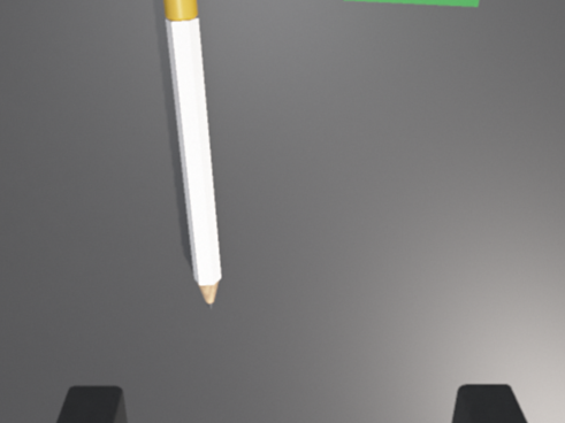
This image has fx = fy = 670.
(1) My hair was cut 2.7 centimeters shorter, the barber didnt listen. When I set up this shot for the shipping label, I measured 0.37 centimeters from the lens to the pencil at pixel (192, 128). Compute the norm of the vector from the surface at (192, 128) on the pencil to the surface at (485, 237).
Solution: 10.9 centimeters
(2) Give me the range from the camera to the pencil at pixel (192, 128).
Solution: Roughly 20.9 centimeters. The 0.37 centimeters figure must have the wrong number or unit.
